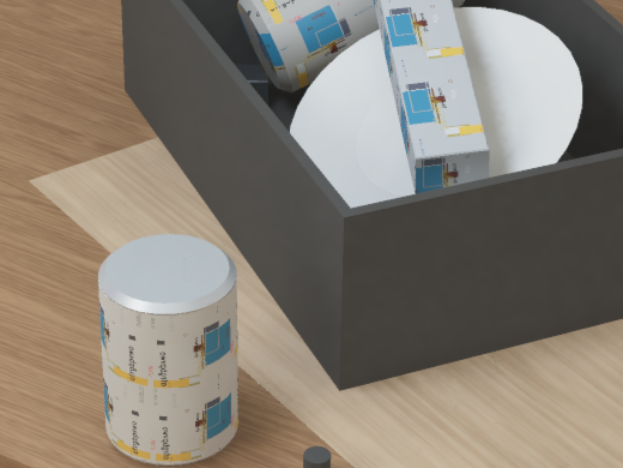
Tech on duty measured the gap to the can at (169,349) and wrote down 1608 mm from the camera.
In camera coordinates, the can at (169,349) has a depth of 1608 mm.
